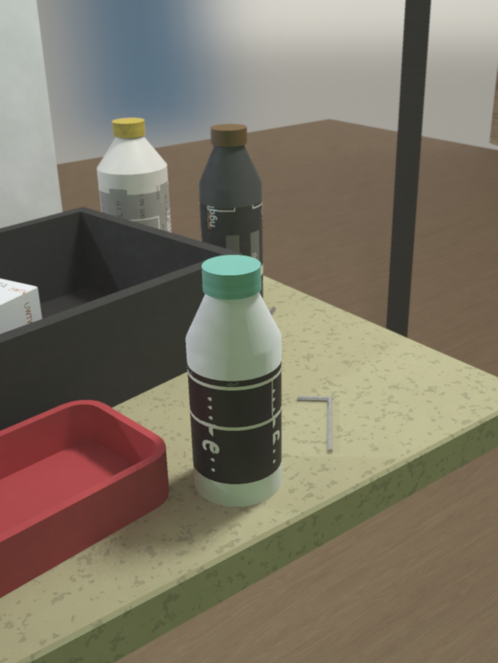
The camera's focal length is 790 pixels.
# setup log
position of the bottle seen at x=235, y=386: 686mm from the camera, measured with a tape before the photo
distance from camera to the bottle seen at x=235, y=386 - 686mm.
